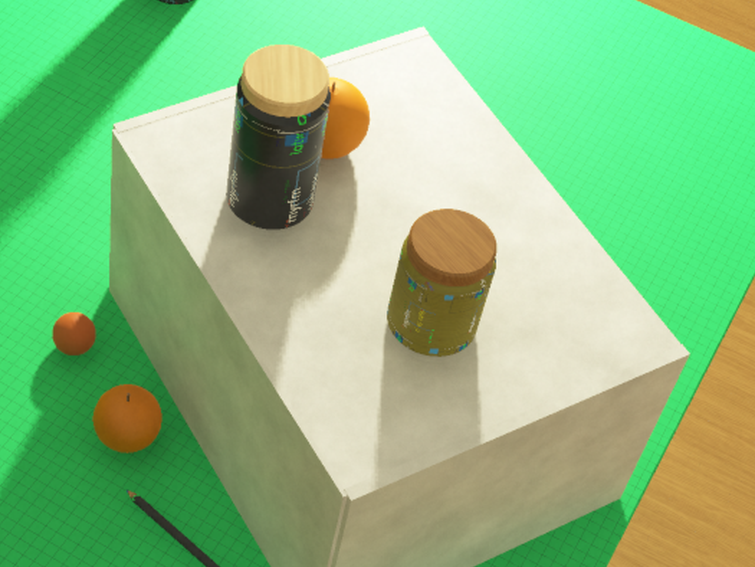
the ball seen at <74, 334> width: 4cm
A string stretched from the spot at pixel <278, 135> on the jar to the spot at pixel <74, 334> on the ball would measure 35cm.
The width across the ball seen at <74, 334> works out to 4cm.
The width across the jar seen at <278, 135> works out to 7cm.
